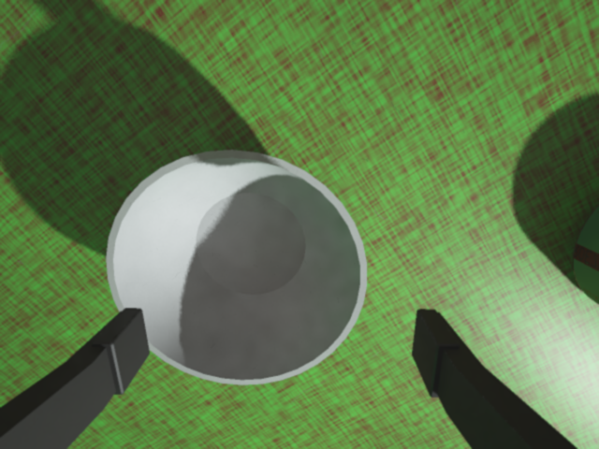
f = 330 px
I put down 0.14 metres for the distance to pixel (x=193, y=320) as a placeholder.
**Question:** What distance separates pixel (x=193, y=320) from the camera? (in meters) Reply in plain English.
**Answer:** Roughly 0.18 metres from the viewpoint.

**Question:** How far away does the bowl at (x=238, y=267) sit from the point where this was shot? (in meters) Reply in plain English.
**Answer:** Its depth is about 0.19 metres.

